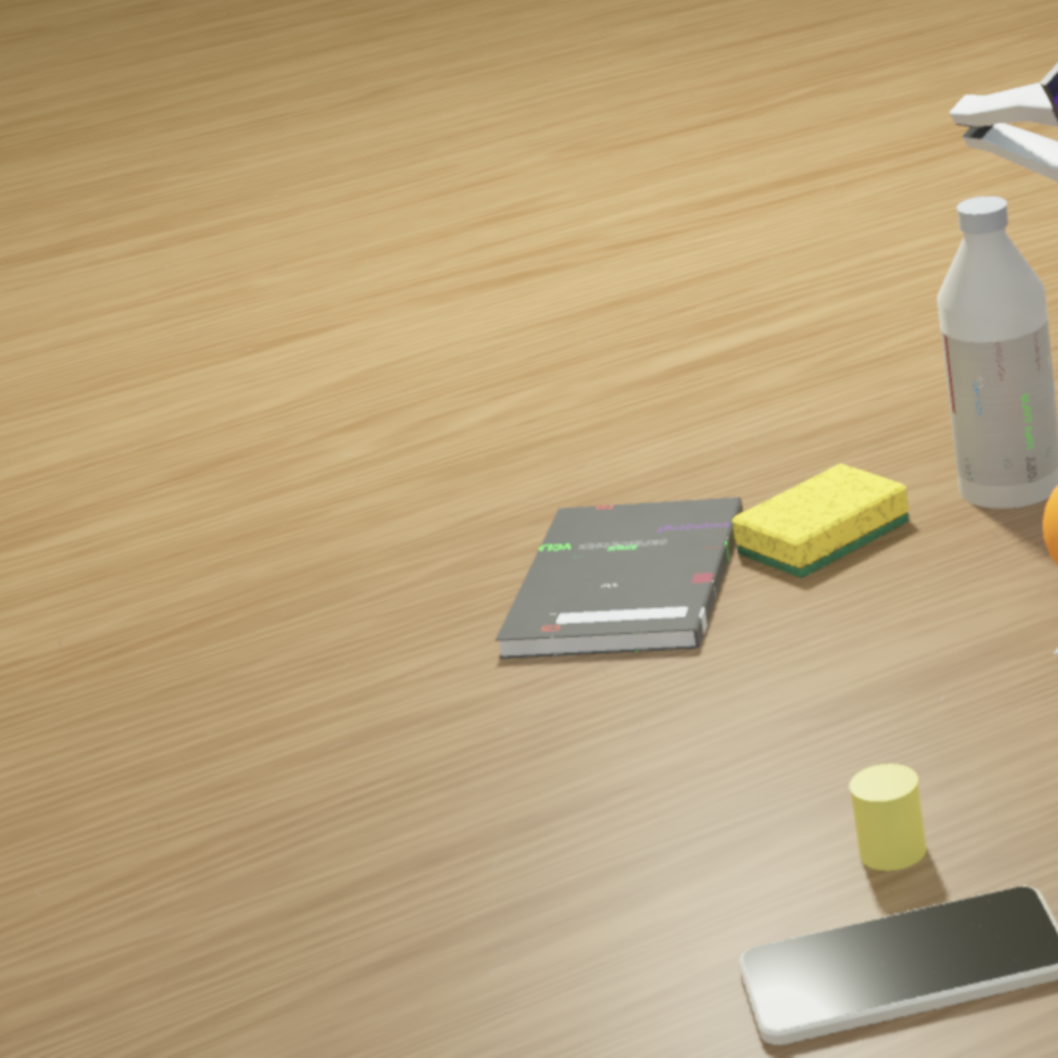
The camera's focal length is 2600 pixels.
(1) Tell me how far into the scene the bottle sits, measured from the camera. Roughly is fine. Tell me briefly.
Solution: The camera sees the bottle at a depth of 159 cm.
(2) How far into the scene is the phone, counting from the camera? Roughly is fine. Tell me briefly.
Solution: The phone has a depth from the camera of 119 cm.
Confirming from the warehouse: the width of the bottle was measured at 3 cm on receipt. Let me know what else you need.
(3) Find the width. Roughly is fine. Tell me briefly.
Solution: The physical width of the bottle comes out to 3 cm.
